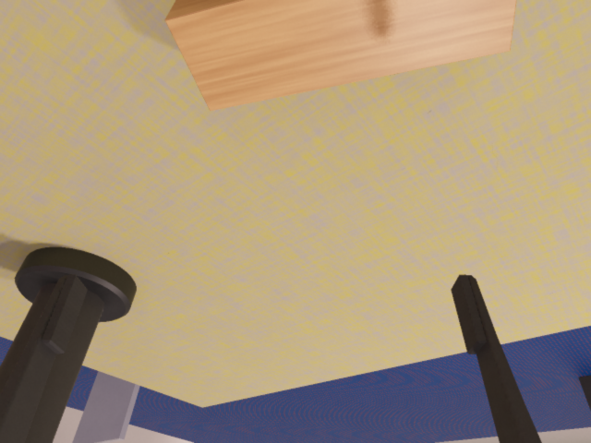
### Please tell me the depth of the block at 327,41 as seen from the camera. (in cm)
14.9 cm

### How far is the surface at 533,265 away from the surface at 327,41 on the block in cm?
24 cm

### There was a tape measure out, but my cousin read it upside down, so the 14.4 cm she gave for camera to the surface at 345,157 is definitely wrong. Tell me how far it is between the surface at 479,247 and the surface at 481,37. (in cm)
17.7 cm

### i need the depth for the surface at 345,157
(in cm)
23.2 cm

